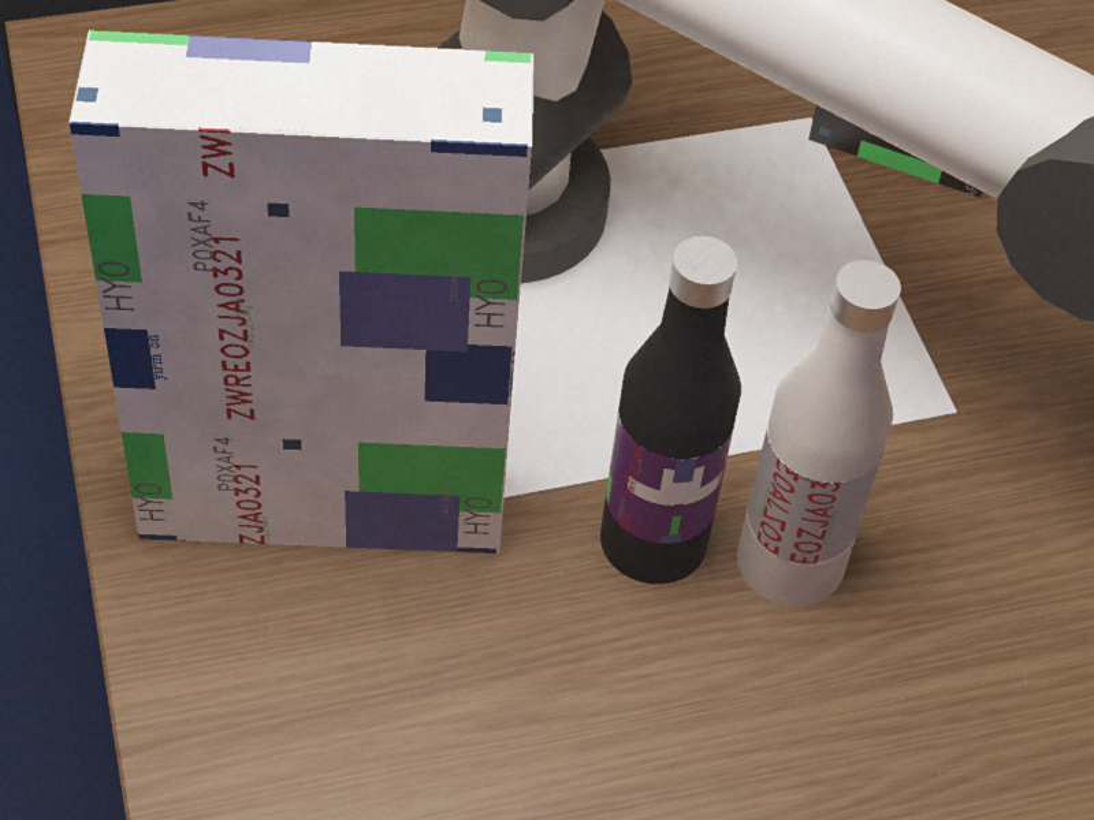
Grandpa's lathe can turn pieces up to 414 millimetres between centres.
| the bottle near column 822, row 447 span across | 58 millimetres. |
